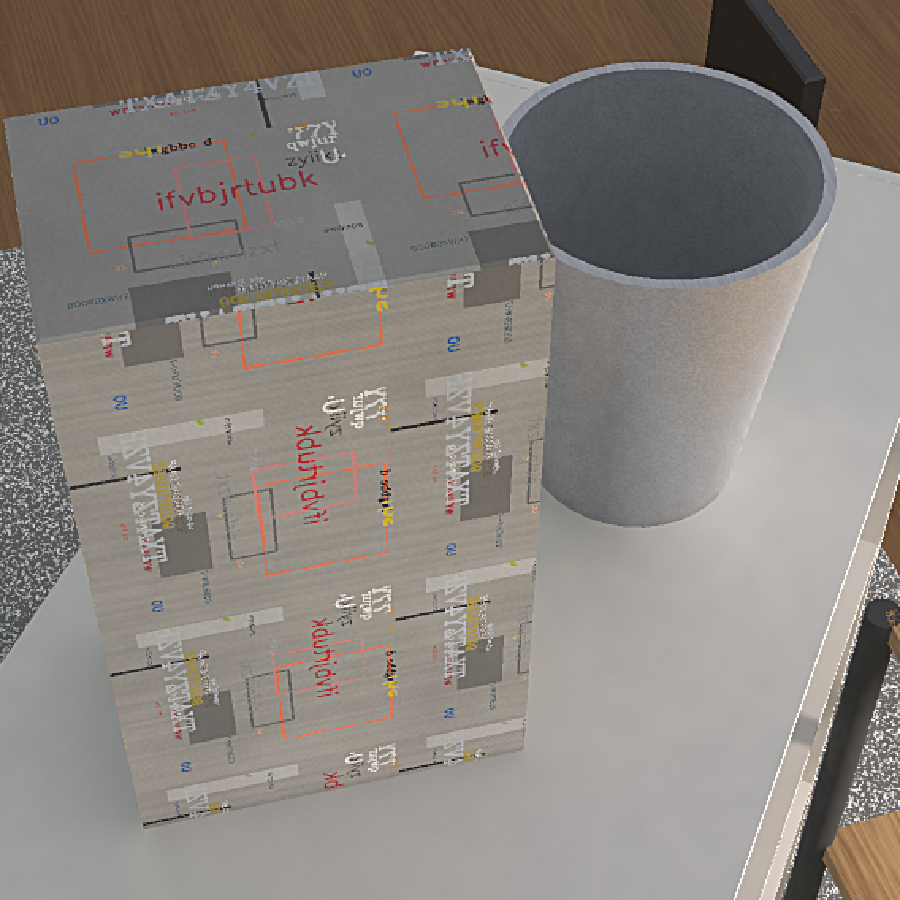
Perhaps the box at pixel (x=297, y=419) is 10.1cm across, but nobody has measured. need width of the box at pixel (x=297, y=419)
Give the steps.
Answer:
Depth ≈ 38.1 cm
Endpoints: (66, 474), (545, 401)
Size in pixels = √((545 − 66)² + (474 − 401)²) = 485 px
Focal length ≈ 1930 px
Actual size = depth × size in pixels / focal length = 38.1 × 485 / 1930 = 9.6 cm
